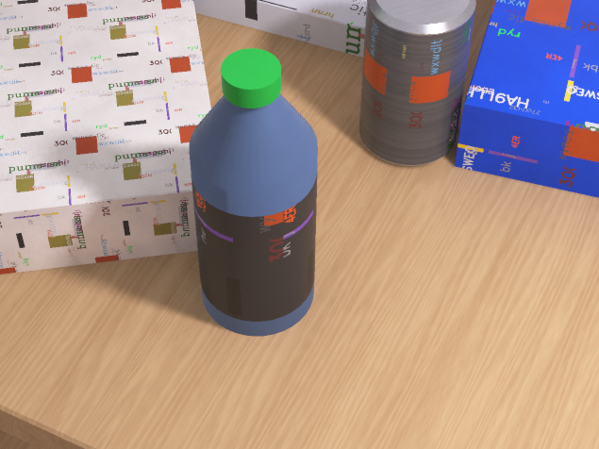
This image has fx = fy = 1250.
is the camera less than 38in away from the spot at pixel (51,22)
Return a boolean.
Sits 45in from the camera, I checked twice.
False
